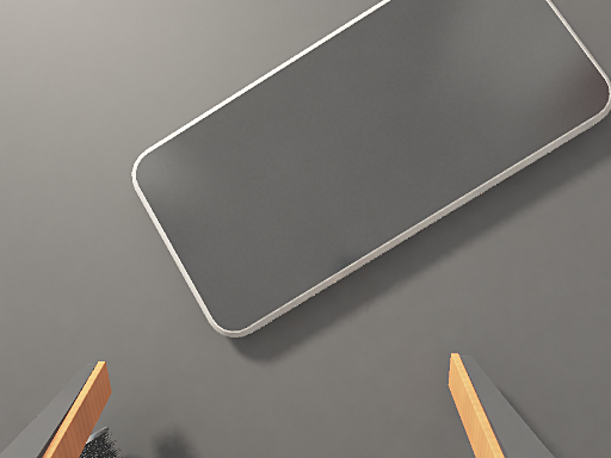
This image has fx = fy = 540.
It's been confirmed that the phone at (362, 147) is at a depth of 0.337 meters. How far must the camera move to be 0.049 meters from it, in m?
It works out to 0.288 meters.

